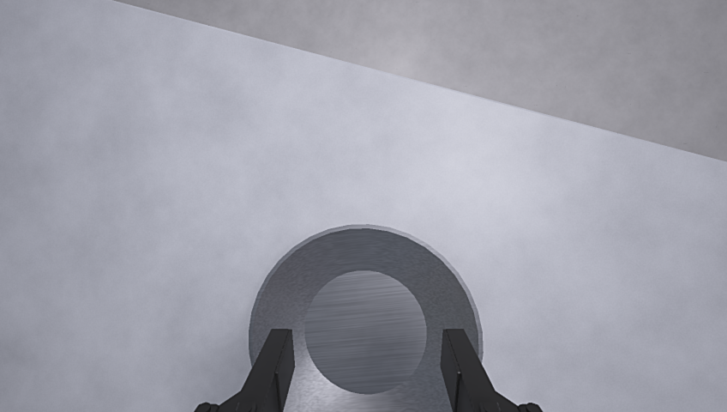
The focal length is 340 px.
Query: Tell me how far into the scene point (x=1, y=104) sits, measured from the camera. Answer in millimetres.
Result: 298 millimetres.
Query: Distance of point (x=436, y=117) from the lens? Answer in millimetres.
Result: It's about 265 millimetres away.
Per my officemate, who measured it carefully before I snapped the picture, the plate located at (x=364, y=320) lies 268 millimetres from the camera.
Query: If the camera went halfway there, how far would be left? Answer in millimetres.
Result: That would be 134 millimetres.
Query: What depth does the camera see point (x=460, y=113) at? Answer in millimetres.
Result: 270 millimetres from the camera.
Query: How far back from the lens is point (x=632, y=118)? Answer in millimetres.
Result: 859 millimetres.
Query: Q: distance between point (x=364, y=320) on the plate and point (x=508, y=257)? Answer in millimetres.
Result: It comes to 123 millimetres.
